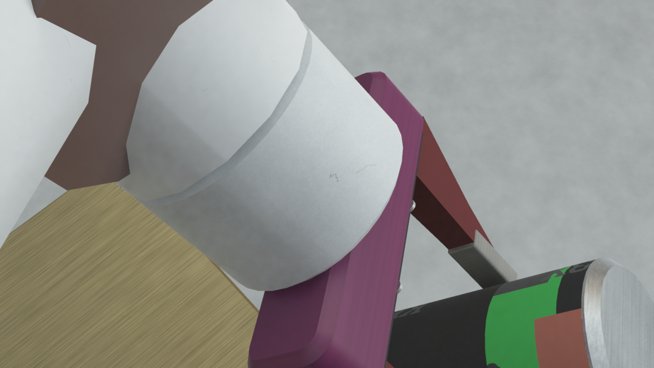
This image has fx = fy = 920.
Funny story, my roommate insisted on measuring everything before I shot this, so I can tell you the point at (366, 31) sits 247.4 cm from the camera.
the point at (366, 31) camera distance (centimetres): 247.4
